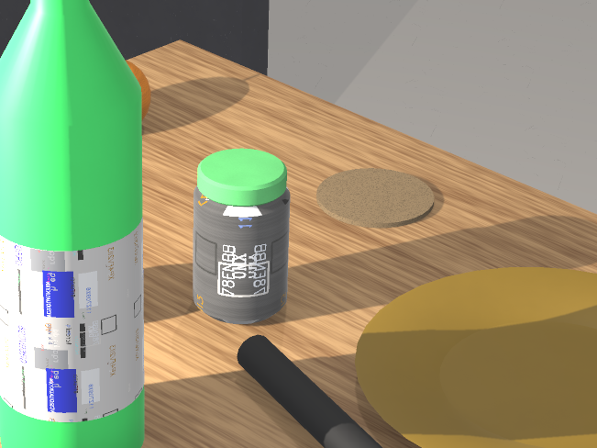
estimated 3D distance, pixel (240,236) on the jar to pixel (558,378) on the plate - 0.23 m
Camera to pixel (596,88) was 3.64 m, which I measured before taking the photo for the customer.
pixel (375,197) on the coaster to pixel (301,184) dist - 0.06 m
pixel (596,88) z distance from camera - 3.64 m
